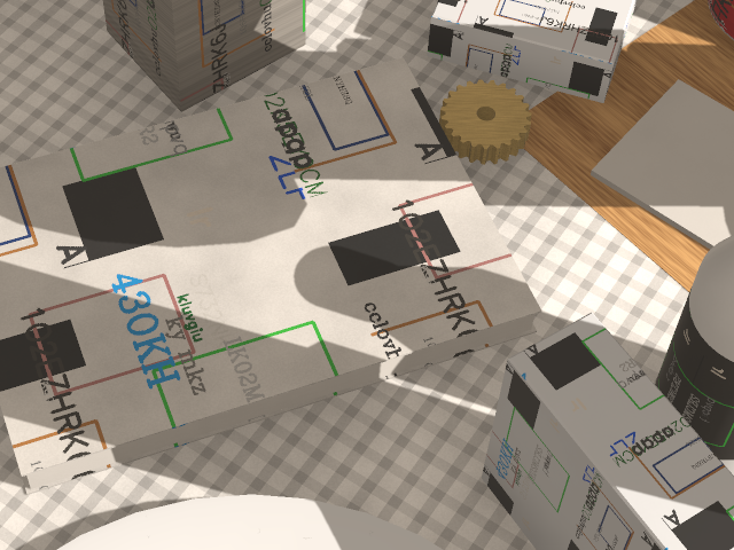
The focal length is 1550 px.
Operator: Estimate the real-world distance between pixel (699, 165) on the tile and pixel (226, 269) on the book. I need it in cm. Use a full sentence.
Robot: In the real scene, pixel (699, 165) on the tile and pixel (226, 269) on the book are separated by 22.4 cm, point to point.
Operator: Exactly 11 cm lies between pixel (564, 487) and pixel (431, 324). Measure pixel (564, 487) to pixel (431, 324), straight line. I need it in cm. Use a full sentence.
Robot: Between pixel (564, 487) and pixel (431, 324), the distance is 11 cm.
